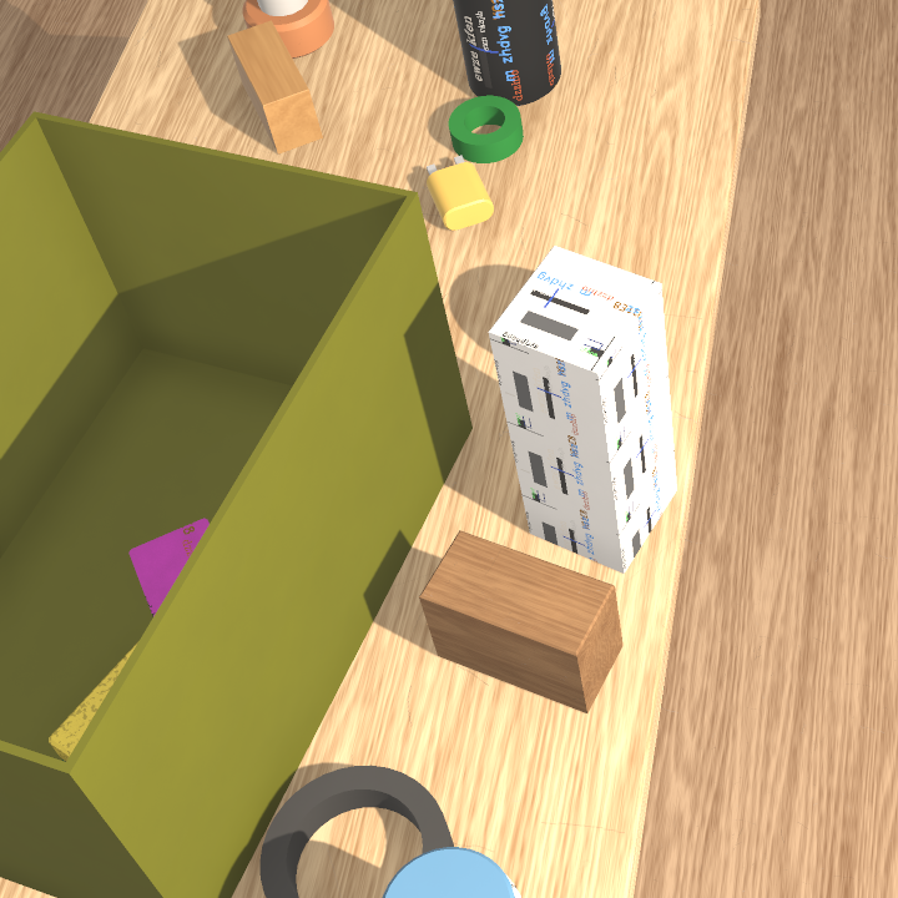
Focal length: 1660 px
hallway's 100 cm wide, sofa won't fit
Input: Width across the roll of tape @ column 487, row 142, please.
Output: roughly 5.6 cm
